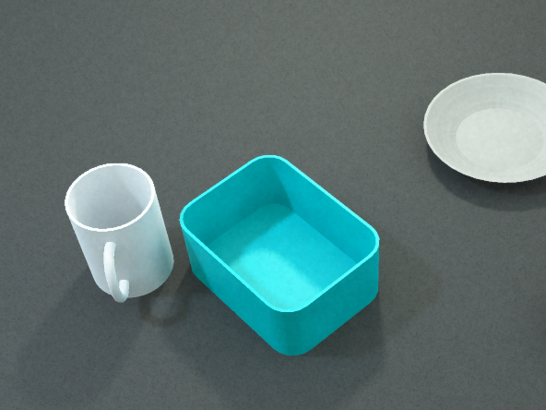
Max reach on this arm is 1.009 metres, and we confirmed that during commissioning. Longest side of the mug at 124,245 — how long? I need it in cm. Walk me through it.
Depth ≈ 94.9 cm
Opposite edges: (97, 166), (148, 293)
Size in the image = √((148 − 97)² + (293 − 166)²) = 137 px
Focal length ≈ 910 px
Real size = depth × size in the image ÷ focal length = 94.9 × 137 ÷ 910 = 14.3 cm
